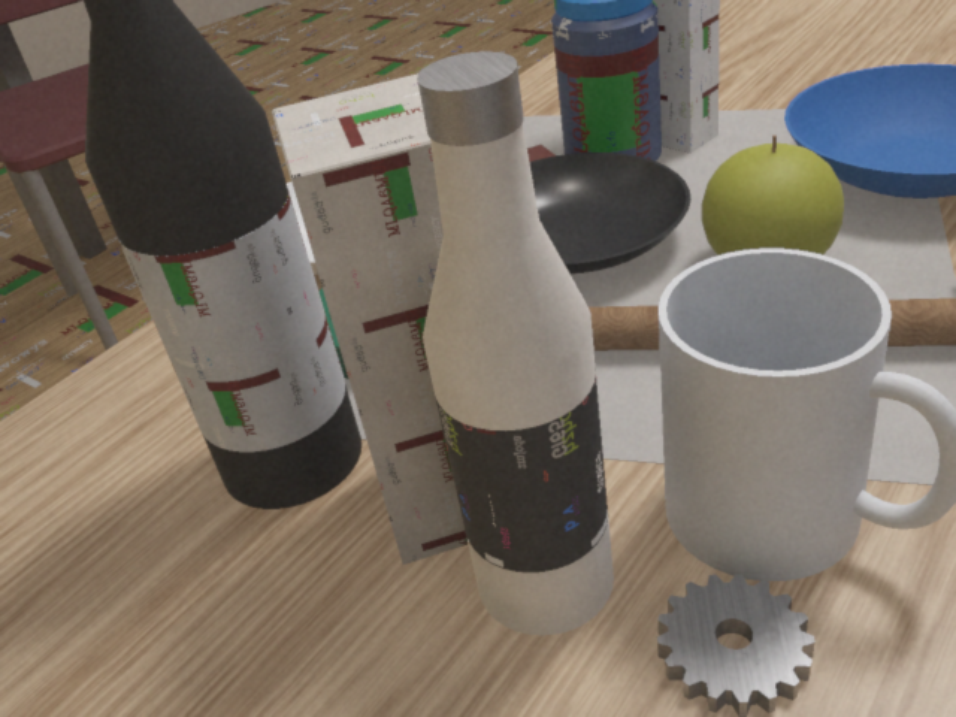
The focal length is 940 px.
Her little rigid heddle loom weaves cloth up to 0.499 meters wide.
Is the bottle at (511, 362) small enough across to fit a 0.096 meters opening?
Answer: yes
